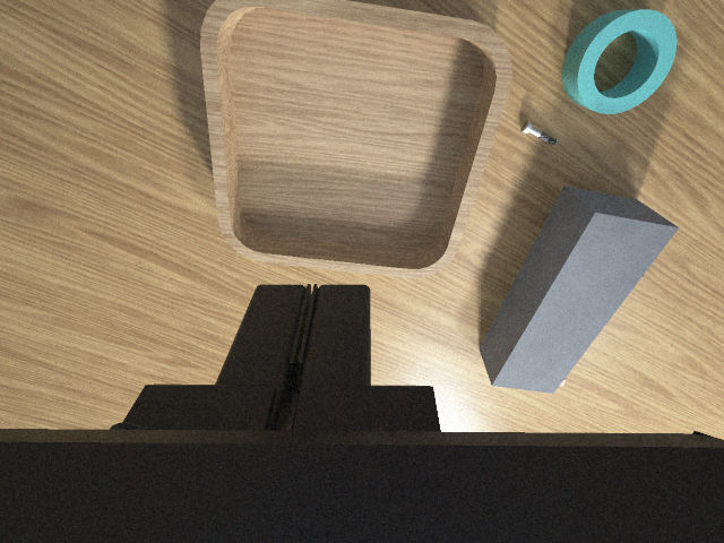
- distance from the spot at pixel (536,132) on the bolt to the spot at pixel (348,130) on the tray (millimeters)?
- 116 millimeters
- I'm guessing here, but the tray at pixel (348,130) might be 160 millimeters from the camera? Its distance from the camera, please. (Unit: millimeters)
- 232 millimeters
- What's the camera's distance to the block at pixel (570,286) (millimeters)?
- 252 millimeters
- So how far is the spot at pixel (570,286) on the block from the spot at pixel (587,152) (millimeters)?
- 89 millimeters
